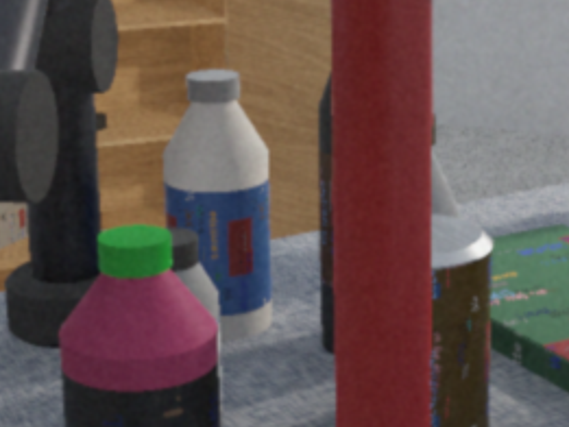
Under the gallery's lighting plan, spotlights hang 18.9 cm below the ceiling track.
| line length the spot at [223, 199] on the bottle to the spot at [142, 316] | 23.7 cm |
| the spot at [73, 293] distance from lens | 82.5 cm |
